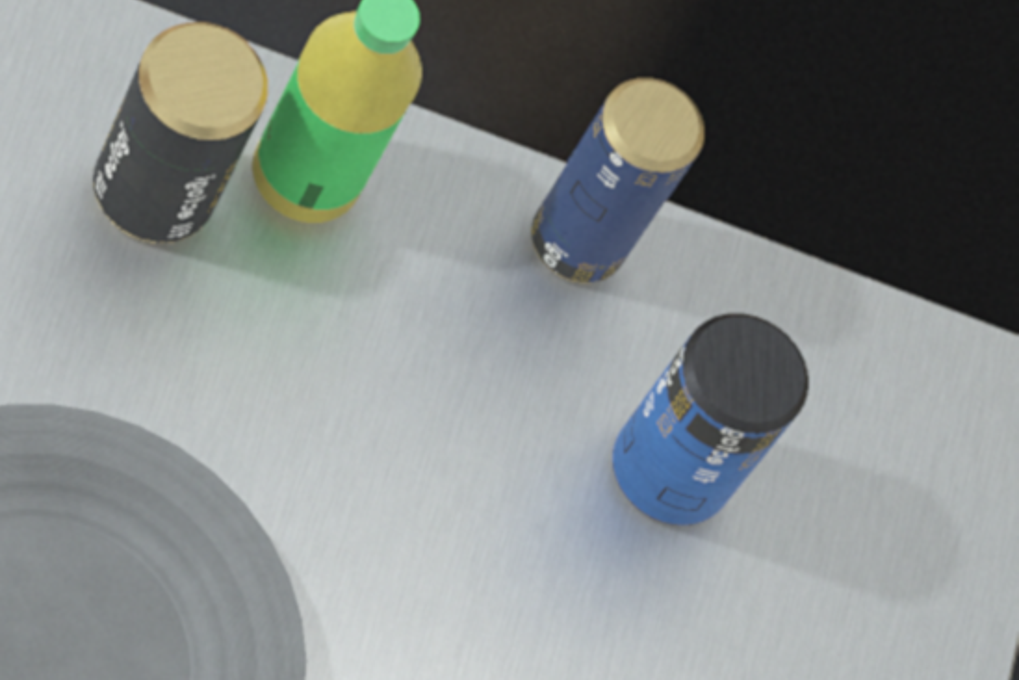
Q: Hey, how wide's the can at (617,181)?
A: I'd say 0.05 m.
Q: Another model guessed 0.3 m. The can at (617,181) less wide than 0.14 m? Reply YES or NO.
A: YES
